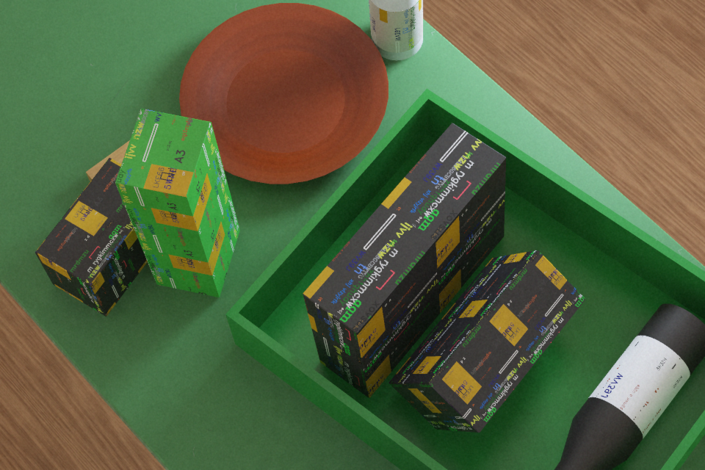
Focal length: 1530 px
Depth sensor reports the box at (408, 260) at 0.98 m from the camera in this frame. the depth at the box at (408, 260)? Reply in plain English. The distance between the lens and the box at (408, 260) is 0.98 m.
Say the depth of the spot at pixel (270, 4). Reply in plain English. The spot at pixel (270, 4) is at a depth of 1.21 m.
